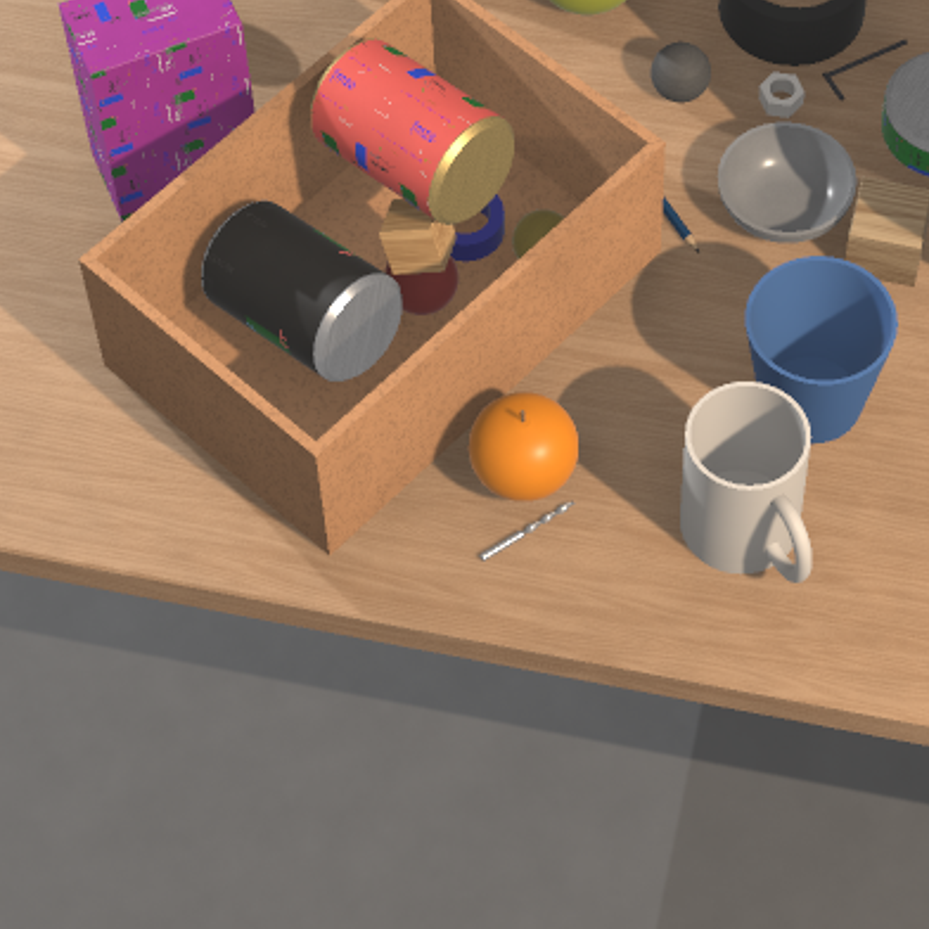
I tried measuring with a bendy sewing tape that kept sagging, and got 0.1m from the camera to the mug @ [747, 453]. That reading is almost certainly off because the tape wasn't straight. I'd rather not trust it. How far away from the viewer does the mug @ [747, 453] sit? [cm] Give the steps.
Physical size: about 7.0 cm
Endpoints: (683, 482), (804, 482)
Size in the image = 804 - 683 = 121 px
Focal length: about 3100 px
Distance from the camera = focal length * physical size / size in the image = 3100 * 7.0 / 121 = 179.3 cm
